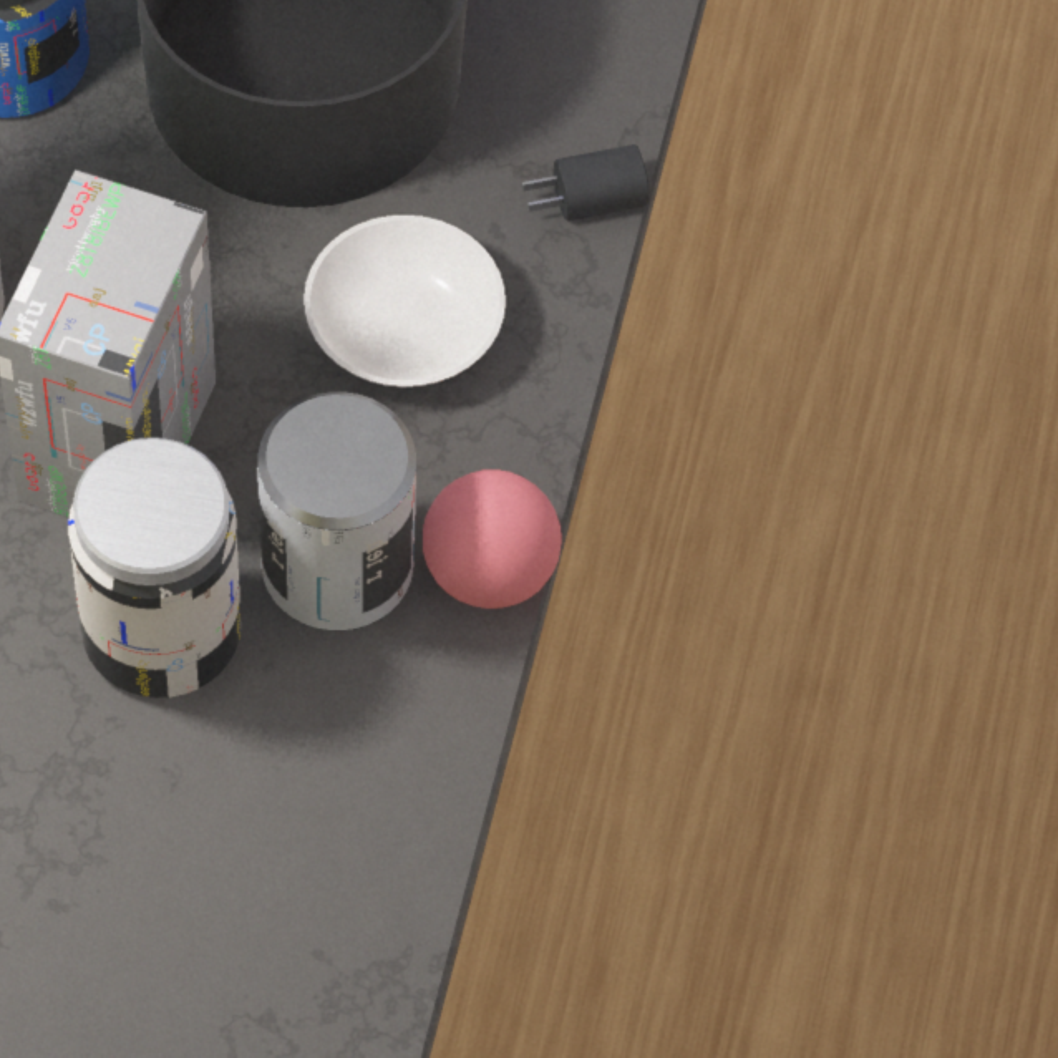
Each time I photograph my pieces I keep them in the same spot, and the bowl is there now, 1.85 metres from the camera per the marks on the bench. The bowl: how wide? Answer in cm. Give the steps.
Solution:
Depth = 185.0 cm (your figure)
Edges: (305, 300), (504, 300)
Size in pixels = 504 − 305 = 199 px
Focal length ≈ 4030 px
Physical size = depth × size in pixels / focal length = 185.0 × 199 / 4030 = 9.1 cm
